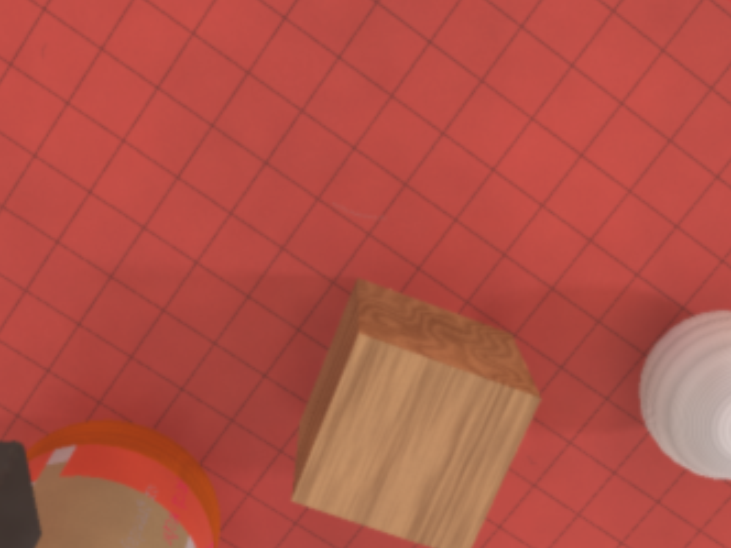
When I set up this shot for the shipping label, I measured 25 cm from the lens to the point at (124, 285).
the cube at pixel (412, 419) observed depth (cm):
21.7
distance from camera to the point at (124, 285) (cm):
25
